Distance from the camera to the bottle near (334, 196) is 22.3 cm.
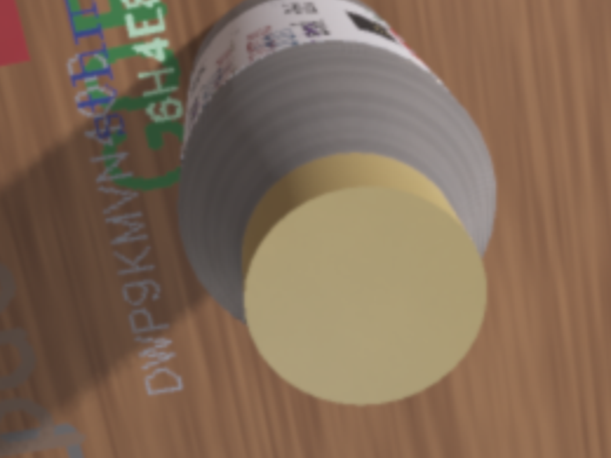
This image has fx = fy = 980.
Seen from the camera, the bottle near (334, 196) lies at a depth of 22.3 cm.
